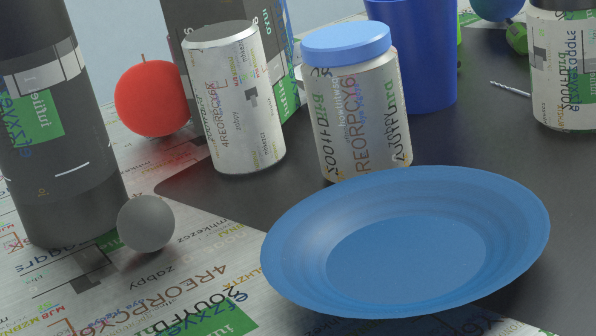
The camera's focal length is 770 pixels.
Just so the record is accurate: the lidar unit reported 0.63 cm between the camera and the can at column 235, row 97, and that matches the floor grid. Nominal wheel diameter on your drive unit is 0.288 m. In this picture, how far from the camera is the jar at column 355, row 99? 0.567 m.
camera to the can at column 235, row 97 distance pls I think there's been a mix-up: it looks like 0.634 m, not 0.63 cm.
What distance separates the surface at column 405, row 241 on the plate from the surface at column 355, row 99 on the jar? 0.116 m.
